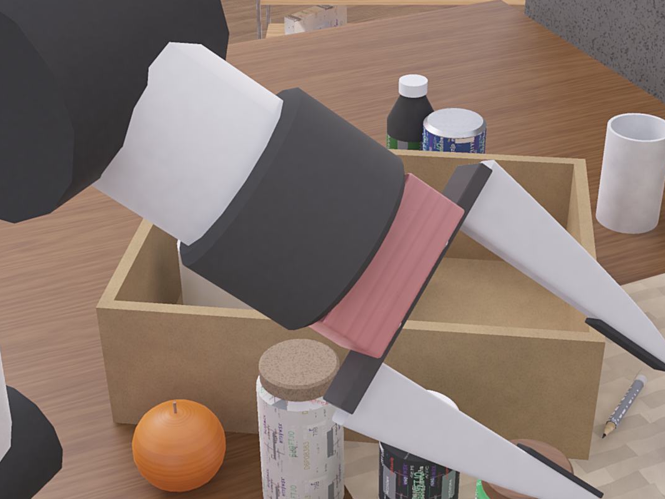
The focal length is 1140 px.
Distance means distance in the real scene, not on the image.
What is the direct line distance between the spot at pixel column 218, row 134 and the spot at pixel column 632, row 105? 1217 mm
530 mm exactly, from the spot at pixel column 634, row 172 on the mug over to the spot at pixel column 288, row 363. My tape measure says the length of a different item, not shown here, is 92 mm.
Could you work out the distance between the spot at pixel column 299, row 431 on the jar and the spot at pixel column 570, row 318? 338 mm
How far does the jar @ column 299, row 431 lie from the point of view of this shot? 824 mm
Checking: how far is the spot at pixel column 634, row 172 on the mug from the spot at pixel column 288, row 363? 530 mm
